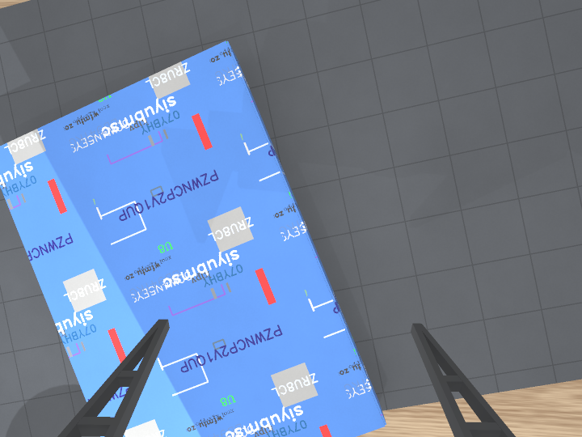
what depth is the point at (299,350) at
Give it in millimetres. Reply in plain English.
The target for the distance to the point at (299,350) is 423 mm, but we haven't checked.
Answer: Roughly 176 millimetres from the viewpoint.
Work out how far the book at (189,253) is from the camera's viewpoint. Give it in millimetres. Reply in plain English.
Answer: It's 180 millimetres away.
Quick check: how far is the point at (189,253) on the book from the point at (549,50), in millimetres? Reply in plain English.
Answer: The distance is about 221 millimetres.
